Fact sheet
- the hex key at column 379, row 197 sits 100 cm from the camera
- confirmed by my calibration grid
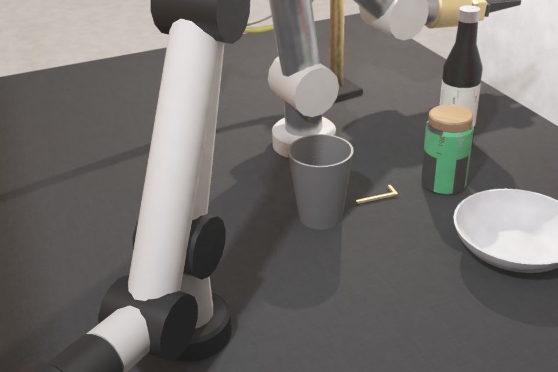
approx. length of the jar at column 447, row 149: 13 cm
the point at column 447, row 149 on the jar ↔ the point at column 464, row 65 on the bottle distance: 16 cm
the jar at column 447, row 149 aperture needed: 7 cm
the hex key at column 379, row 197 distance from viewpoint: 100 cm
